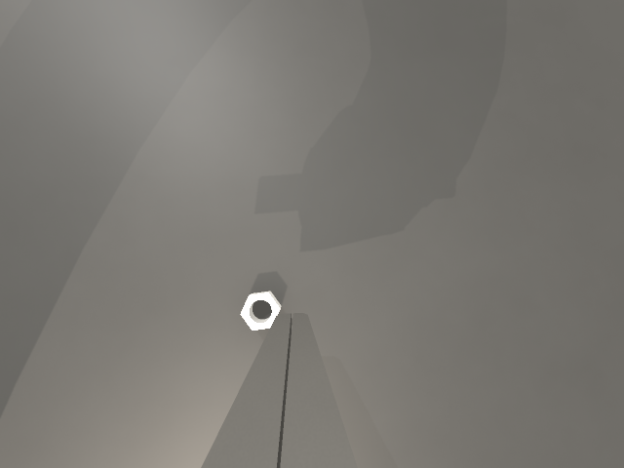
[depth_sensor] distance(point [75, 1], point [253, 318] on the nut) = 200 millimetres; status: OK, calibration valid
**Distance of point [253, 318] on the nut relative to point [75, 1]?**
200 millimetres.

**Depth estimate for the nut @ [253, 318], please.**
About 117 millimetres.

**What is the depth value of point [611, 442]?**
About 125 millimetres.

